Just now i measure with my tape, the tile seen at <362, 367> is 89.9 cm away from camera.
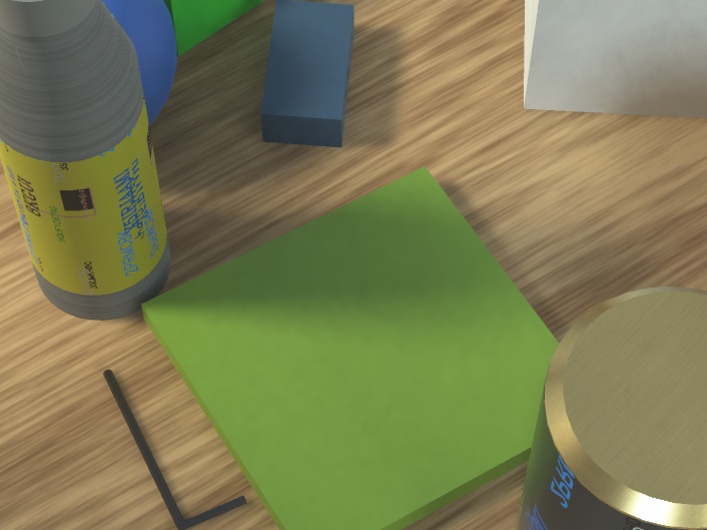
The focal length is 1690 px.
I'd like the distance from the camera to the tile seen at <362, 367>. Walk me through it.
Distance from the camera ~ 89.9 cm (given)
No estimate is needed, so the answer is 89.9 cm.
